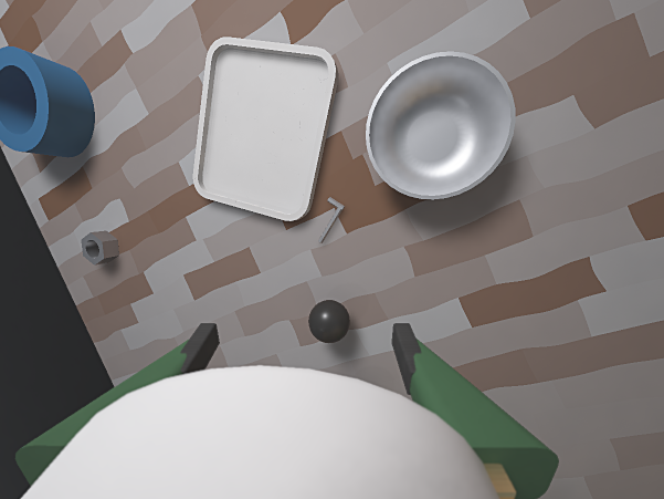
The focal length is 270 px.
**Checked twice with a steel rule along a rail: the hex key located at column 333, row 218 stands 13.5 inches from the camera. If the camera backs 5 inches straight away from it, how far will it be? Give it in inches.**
18.5 inches

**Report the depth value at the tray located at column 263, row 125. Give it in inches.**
13.7 inches

